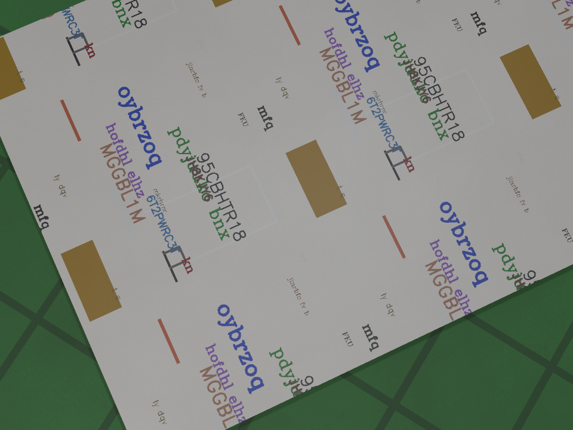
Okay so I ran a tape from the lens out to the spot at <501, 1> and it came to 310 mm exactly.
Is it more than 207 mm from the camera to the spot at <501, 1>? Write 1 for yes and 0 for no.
1
